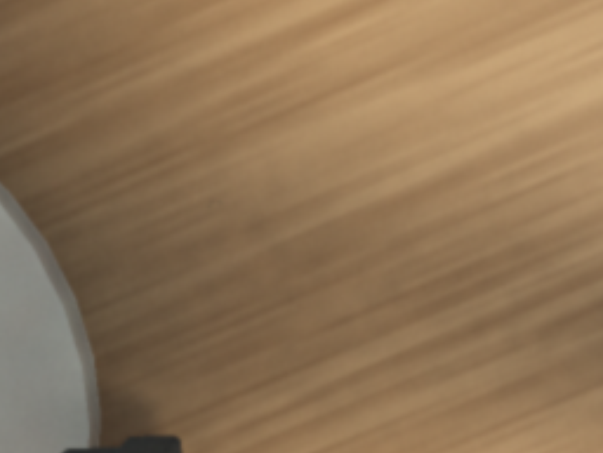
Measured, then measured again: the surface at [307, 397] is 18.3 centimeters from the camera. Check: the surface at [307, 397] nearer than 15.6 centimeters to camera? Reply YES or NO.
NO.
